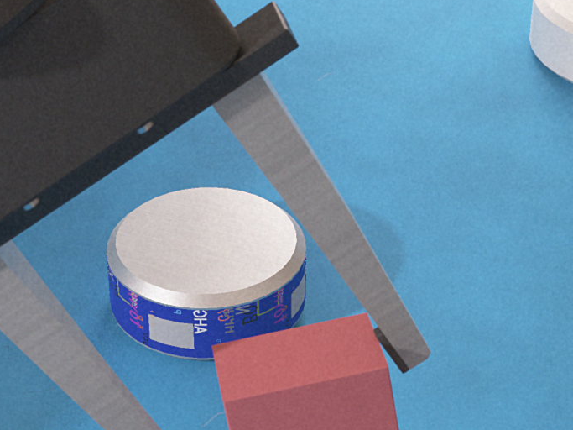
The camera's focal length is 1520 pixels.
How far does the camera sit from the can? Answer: 0.625 m
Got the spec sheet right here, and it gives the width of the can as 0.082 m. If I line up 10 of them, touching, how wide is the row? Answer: 0.82 m
